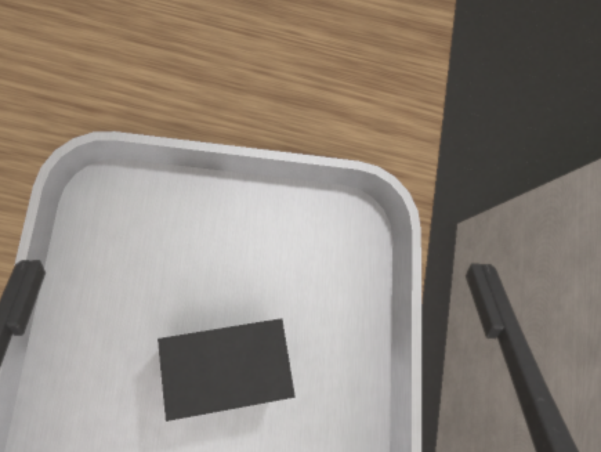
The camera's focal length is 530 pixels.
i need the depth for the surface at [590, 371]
77cm

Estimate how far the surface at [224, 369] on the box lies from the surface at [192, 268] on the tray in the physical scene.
11.5cm

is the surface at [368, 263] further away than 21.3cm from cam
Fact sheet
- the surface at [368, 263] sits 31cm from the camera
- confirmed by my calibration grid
yes

